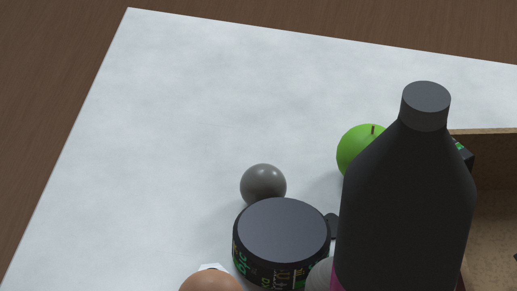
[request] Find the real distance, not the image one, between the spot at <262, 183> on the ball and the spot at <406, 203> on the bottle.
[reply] 0.322 meters
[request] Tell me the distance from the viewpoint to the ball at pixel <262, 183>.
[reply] 1.056 meters
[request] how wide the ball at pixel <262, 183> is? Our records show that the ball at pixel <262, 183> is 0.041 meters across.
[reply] 0.041 meters
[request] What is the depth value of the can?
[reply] 1.004 meters
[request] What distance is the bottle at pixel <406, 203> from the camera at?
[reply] 0.742 meters
